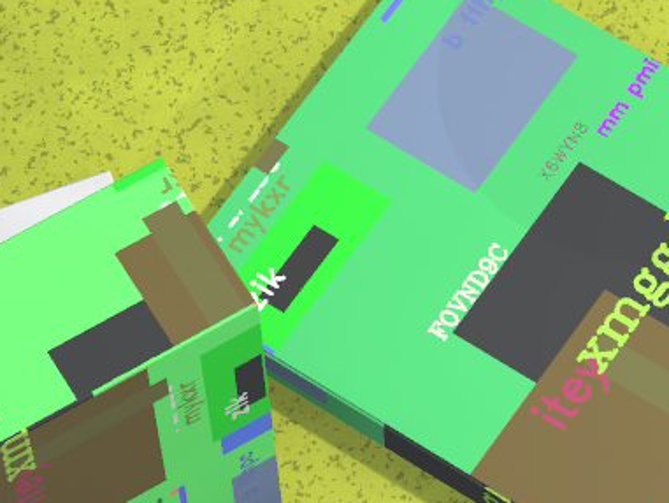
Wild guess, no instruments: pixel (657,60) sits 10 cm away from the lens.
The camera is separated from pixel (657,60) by 160 cm.
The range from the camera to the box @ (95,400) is 138 cm.
